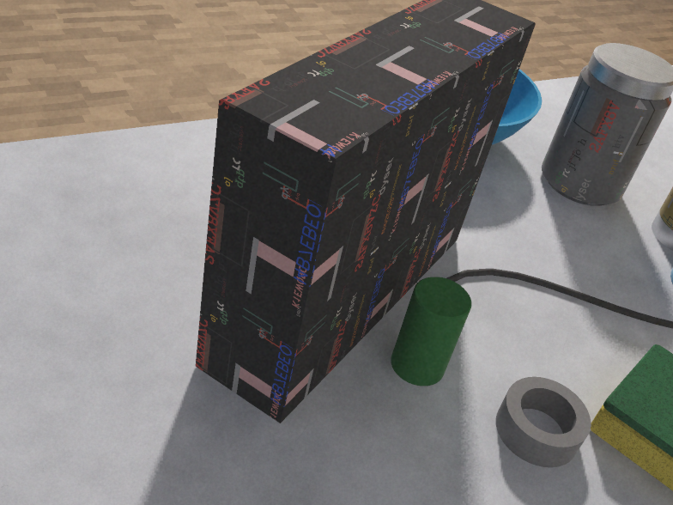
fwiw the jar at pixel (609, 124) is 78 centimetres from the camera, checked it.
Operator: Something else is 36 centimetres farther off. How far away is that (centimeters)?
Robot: 114
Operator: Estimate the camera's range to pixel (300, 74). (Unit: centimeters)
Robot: 47.1
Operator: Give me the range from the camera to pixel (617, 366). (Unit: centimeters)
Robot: 65.9
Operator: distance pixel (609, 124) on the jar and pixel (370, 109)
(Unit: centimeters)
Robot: 42
